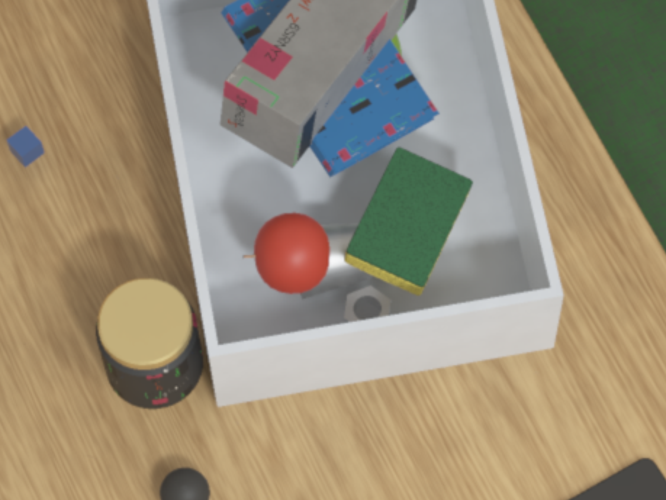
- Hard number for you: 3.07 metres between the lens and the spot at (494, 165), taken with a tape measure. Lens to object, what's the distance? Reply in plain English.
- Along the camera's viewing axis, the spot at (494, 165) is 3.07 metres out.
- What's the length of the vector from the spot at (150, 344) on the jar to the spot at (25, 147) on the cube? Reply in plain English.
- Between the spot at (150, 344) on the jar and the spot at (25, 147) on the cube, the distance is 0.38 metres.
